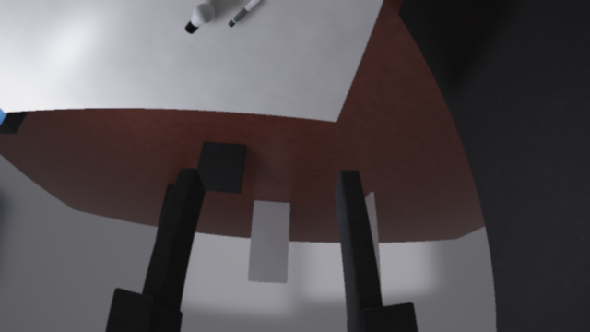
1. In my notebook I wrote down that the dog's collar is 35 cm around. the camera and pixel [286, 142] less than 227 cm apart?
yes
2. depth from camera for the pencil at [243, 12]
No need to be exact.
Roughly 28 cm from the viewpoint.
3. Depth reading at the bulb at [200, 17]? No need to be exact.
About 26 cm from the camera.
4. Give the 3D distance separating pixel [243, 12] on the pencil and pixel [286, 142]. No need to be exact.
Roughly 147 cm in a straight line.
